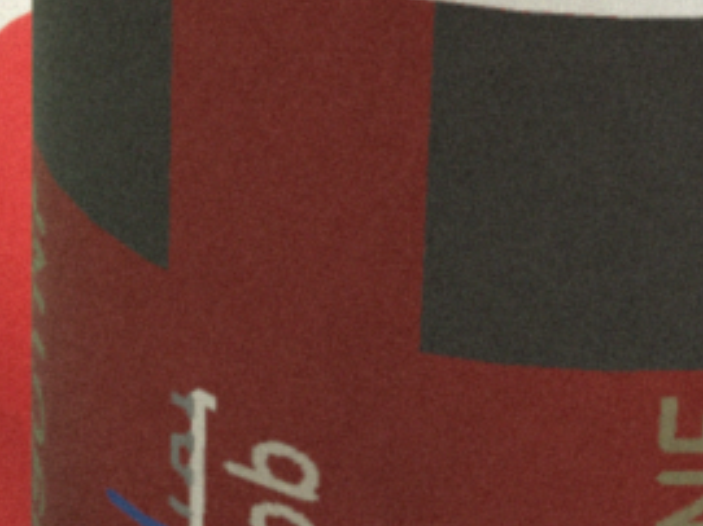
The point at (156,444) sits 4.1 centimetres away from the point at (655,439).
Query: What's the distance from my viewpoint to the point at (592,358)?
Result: ~34 centimetres
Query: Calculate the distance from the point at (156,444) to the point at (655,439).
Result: 4.1 centimetres
